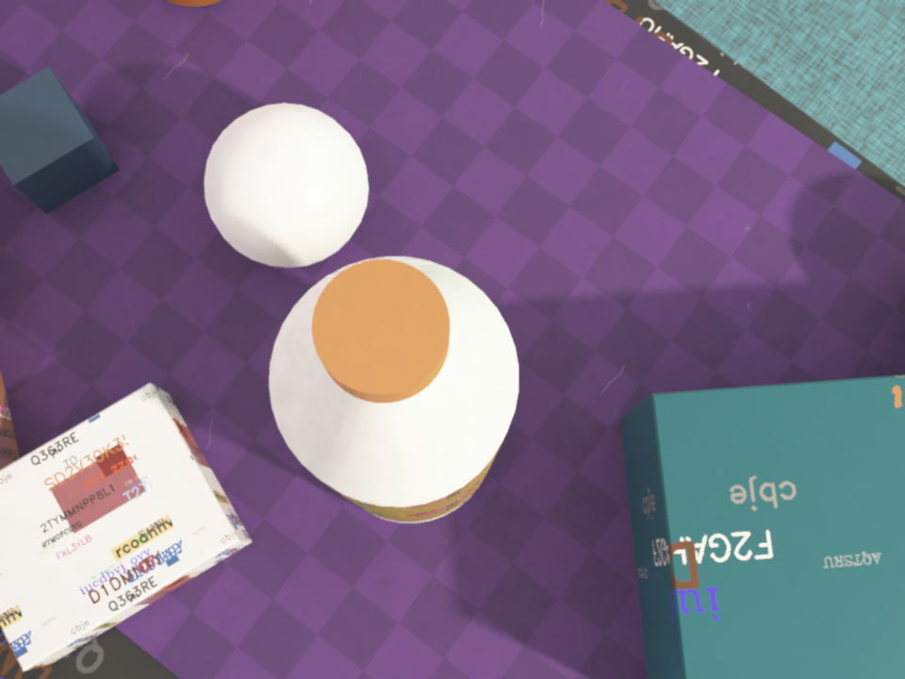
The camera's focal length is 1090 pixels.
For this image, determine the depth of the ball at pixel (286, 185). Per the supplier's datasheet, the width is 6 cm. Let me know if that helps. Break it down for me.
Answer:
Real size ≈ 6.0 cm (from the question)
Endpoints: (228, 127), (344, 244)
Size in the image = √((344 − 228)² + (244 − 127)²) = 165 px
Distance from the camera = focal length × real size ÷ size in the image = 1090 × 6.0 ÷ 165 = 39.6 cm
